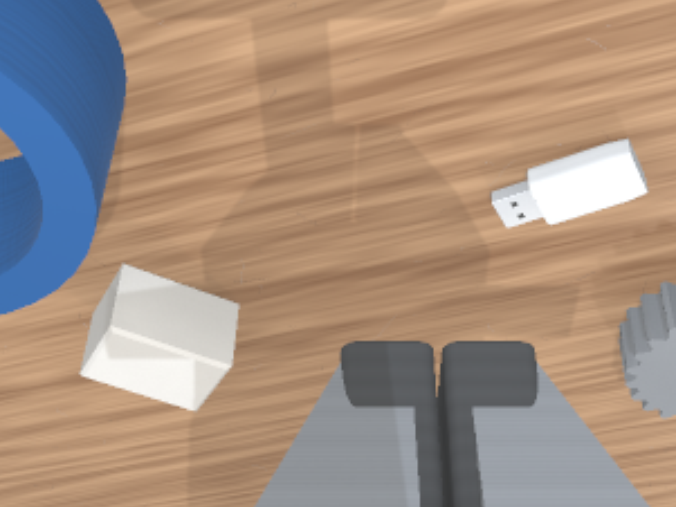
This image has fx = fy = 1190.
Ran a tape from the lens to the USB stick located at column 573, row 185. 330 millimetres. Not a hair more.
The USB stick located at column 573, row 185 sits 330 millimetres from the camera.
